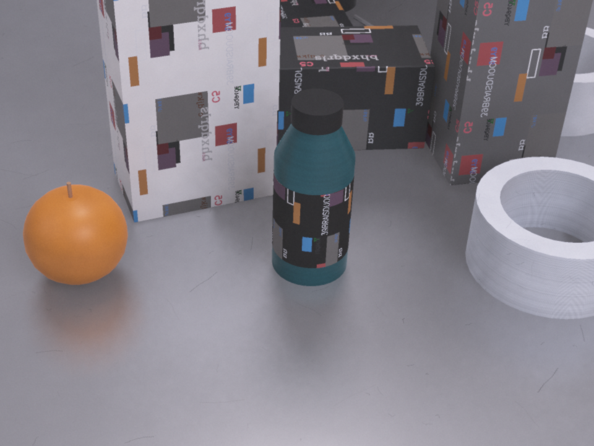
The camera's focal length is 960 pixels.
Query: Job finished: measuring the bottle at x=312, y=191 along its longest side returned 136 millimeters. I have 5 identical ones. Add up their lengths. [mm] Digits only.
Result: 680
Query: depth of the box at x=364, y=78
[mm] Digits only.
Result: 745
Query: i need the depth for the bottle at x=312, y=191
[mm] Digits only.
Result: 604
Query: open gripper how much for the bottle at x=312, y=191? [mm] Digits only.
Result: 51
